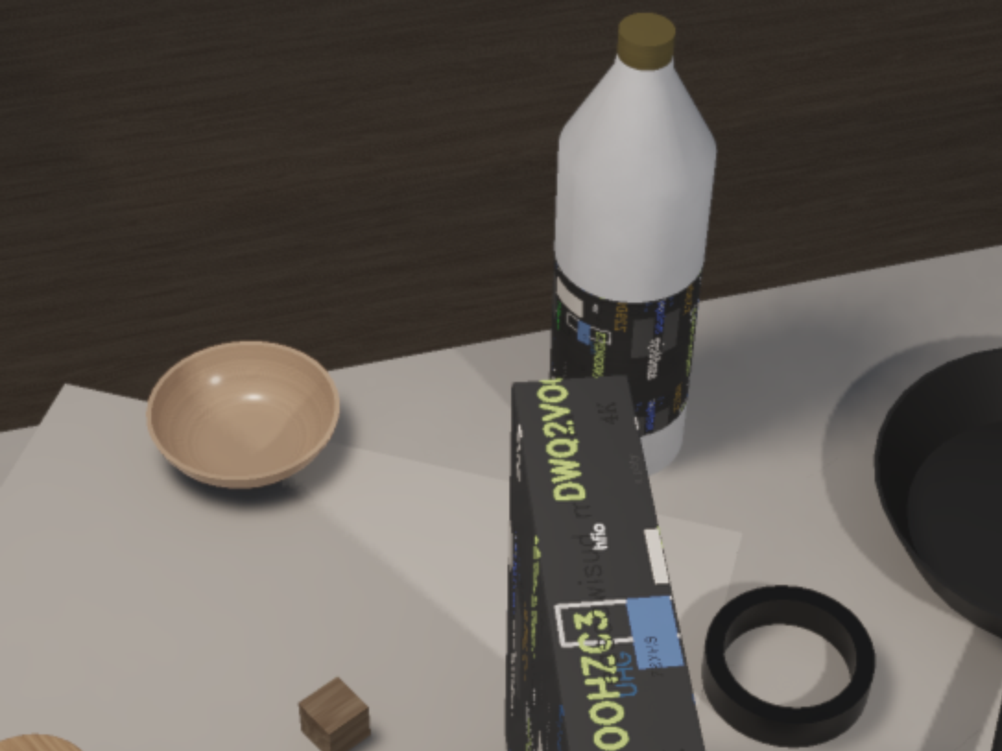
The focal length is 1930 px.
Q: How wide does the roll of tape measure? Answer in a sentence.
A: The roll of tape has a width of 0.096 m.
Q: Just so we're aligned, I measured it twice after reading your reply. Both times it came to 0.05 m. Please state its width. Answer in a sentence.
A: The roll of tape measures 0.05 m across.
